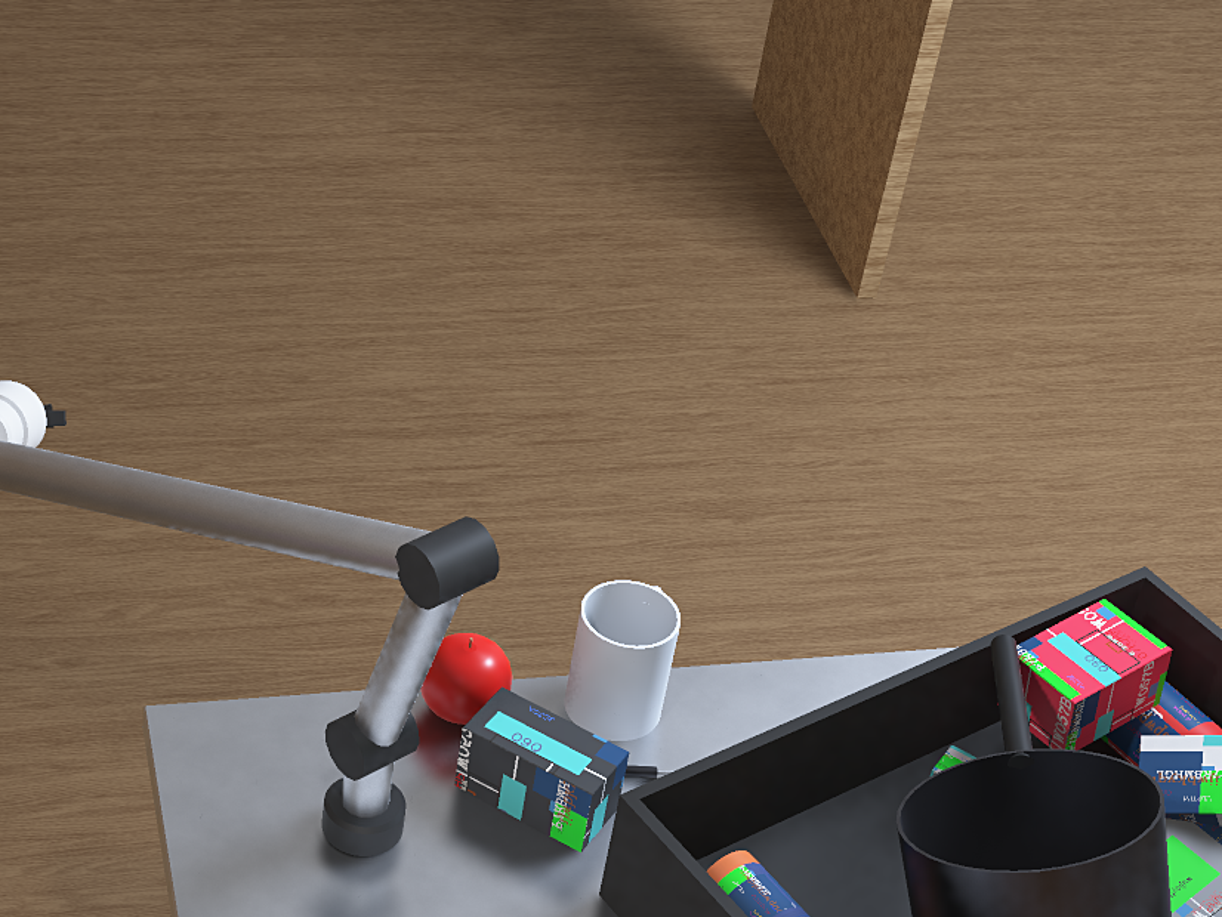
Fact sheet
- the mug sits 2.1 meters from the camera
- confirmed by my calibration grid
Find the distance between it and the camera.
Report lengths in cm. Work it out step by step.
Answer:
Distance ≈ 210.0 cm (as stated)
No estimate is needed, so the answer is 210.0 cm.
